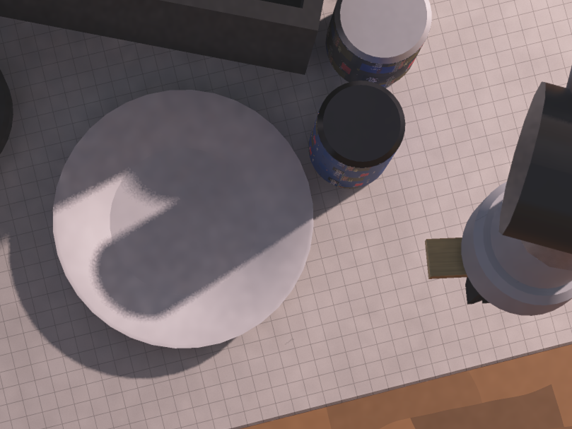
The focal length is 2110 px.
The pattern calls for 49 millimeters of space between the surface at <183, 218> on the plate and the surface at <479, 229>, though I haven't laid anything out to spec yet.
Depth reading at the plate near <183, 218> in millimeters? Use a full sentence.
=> The distance from the camera to the plate near <183, 218> is 1675 millimeters.
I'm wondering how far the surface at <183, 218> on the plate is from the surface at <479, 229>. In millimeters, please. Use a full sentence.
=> Taking depth into account, the surface at <183, 218> on the plate and the surface at <479, 229> are 521 millimeters apart.
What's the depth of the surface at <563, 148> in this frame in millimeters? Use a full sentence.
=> Seen from the camera, the surface at <563, 148> lies at a depth of 1033 millimeters.
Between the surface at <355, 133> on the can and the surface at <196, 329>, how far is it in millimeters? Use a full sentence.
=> Measured in 3D, the distance from the surface at <355, 133> on the can to the surface at <196, 329> is 210 millimeters.
